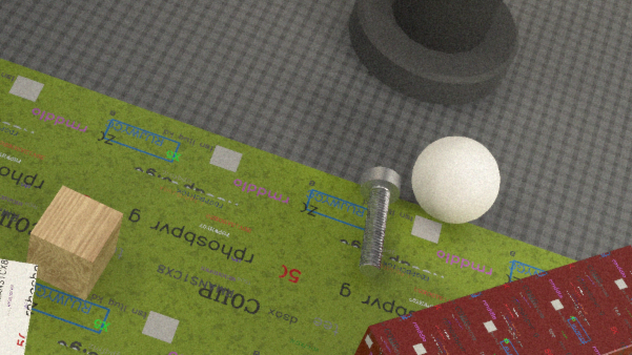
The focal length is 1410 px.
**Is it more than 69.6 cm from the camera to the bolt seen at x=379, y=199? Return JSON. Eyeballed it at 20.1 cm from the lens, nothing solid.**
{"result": true}

